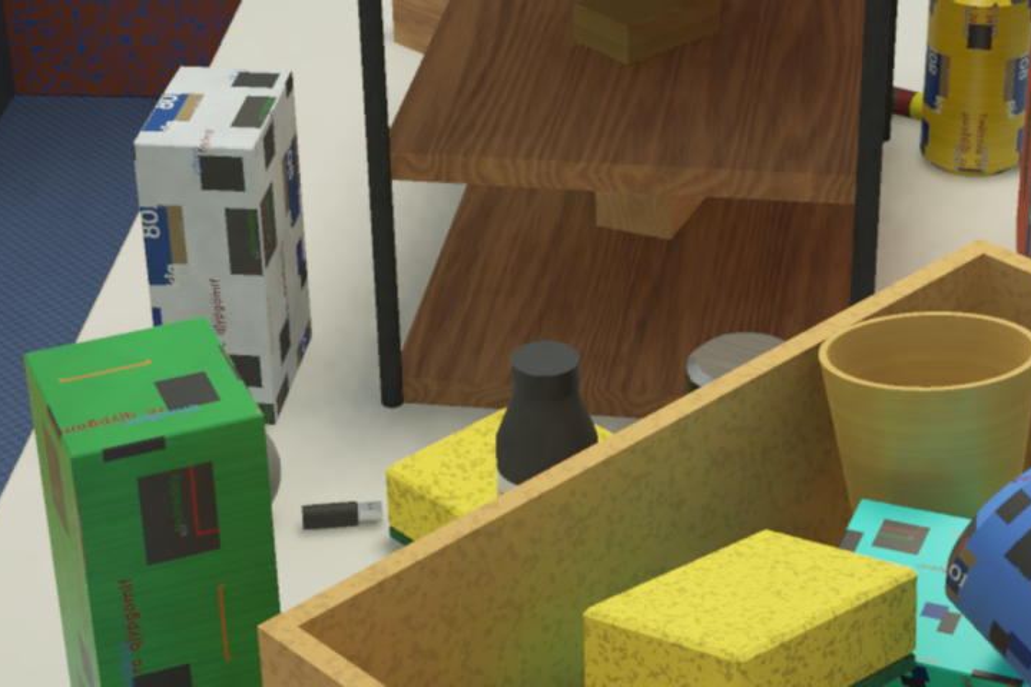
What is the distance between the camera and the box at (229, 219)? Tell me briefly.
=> The camera is 125.4 centimeters from the box at (229, 219).
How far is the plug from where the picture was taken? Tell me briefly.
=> Estimated at 122.3 centimeters.
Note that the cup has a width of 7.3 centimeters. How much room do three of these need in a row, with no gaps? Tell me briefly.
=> That comes to 21.9 centimeters.
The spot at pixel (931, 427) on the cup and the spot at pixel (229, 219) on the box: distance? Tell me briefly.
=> 39.6 centimeters
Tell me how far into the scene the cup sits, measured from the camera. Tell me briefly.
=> 92.3 centimeters.
